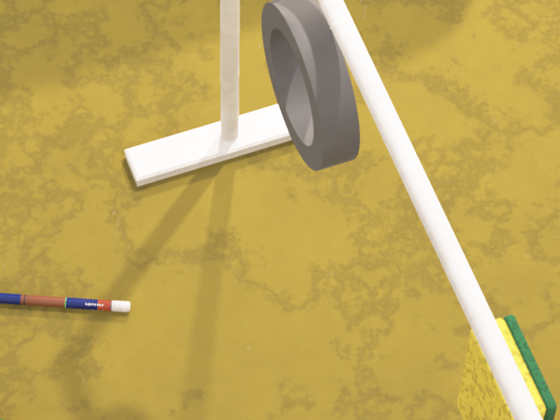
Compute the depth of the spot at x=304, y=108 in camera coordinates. 1.55 metres
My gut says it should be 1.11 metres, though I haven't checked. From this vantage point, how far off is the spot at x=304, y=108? 1.55 metres
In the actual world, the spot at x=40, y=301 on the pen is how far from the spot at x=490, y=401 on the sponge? 0.53 metres
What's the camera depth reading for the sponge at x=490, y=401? 1.37 metres
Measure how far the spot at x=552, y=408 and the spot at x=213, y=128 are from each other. 0.6 metres
